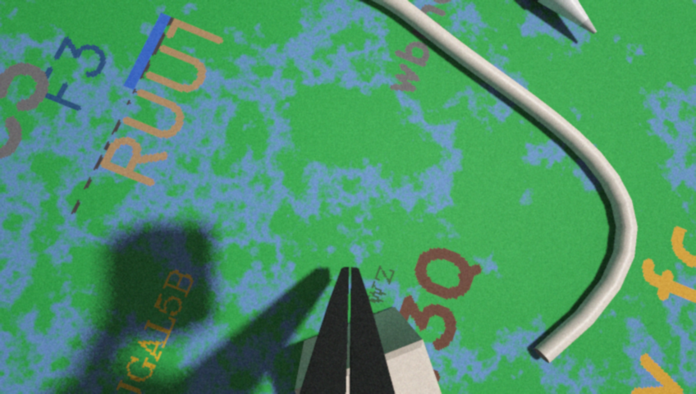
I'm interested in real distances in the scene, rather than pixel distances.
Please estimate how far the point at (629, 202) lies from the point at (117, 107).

21.5 centimetres

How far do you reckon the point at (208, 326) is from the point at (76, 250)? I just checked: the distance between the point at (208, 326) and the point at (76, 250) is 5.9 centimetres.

5.9 centimetres

